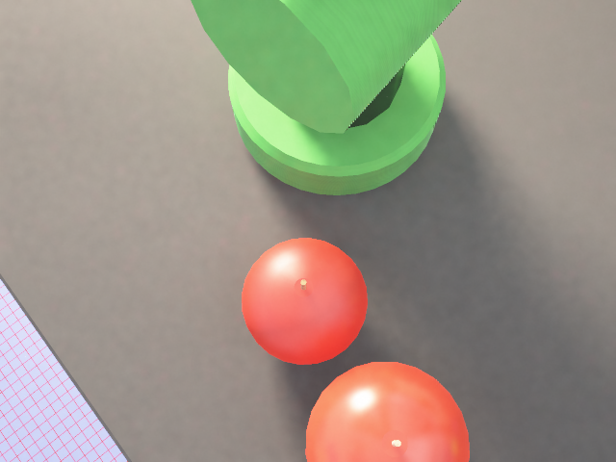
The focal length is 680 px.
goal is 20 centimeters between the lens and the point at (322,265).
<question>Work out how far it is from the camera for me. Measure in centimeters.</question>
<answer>About 31 centimeters</answer>
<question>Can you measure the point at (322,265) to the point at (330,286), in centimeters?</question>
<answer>About 1.1 centimeters</answer>
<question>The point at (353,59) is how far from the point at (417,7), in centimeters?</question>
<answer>About 3.6 centimeters</answer>
